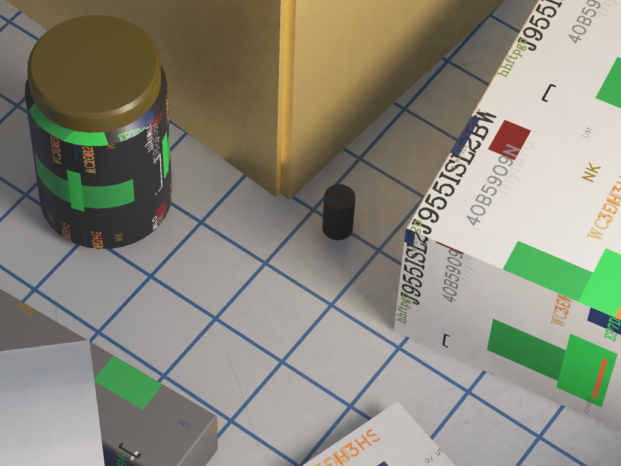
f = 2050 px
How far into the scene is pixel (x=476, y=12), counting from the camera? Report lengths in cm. 114.9cm
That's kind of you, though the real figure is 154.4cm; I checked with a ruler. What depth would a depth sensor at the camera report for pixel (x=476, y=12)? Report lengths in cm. 154.4cm
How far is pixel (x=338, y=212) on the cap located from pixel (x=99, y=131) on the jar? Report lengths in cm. 19cm
